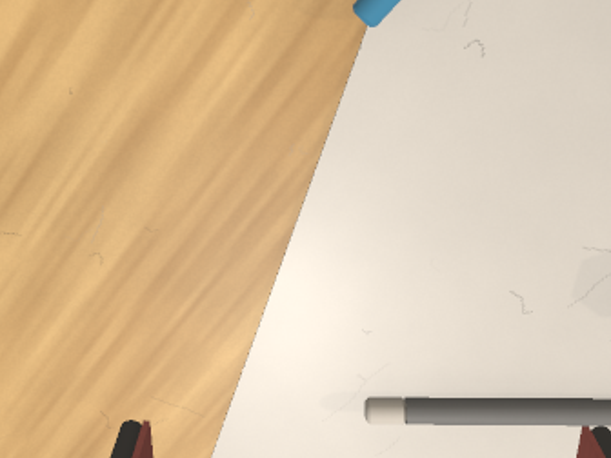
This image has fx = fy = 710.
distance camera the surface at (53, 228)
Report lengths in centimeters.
18.7 cm.
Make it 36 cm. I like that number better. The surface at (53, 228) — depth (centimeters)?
18.7 cm.
